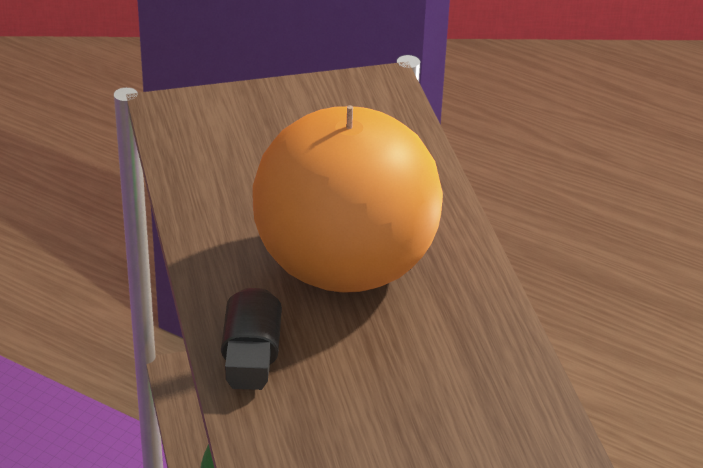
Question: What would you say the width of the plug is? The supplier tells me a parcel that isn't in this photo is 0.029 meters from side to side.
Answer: 0.023 meters.

